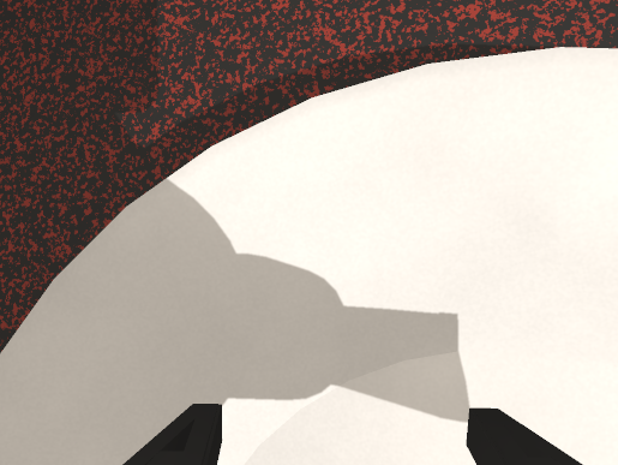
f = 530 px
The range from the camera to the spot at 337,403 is 0.109 m.
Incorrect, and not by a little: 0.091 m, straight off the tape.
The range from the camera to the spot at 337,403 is 0.091 m.
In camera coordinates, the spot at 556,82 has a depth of 0.074 m.
